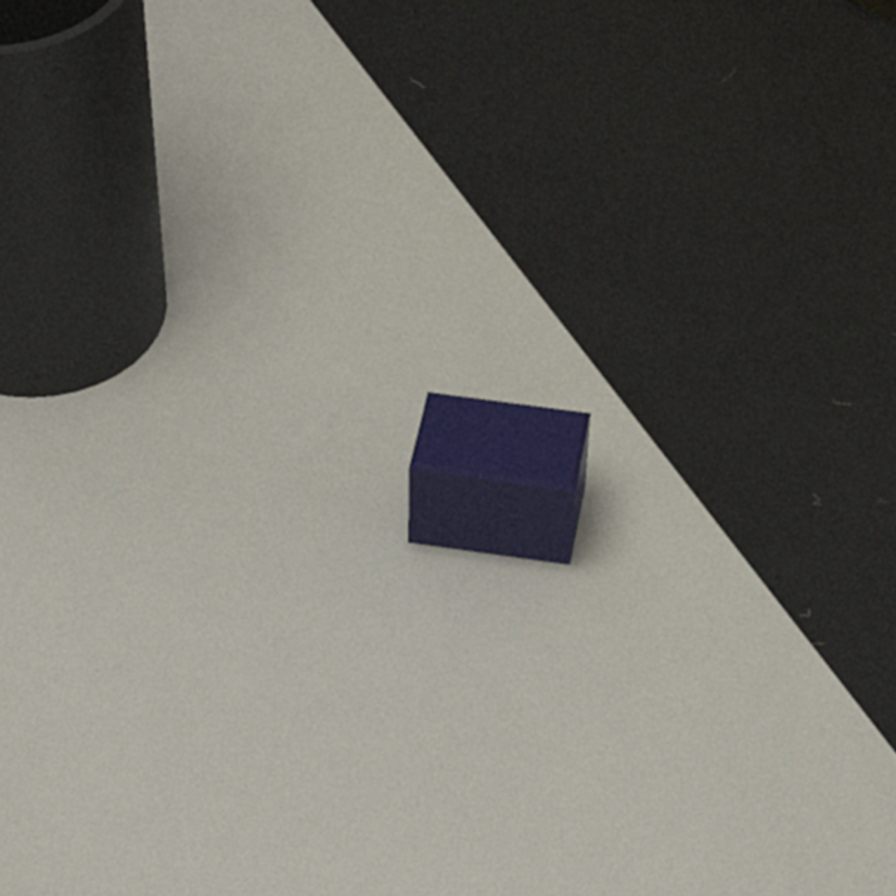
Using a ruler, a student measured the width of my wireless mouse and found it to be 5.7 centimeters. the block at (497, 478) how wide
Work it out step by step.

Distance from the camera ~ 69.2 cm
Opposite edges: (410, 465), (584, 489)
Size in pixels = sqrt((584 - 410)**2 + (489 - 465)**2) = 176 px
Focal length ~ 2990 px
Real size = distance from the camera * size in pixels / focal length = 69.2 * 176 / 2990 = 4.1 cm
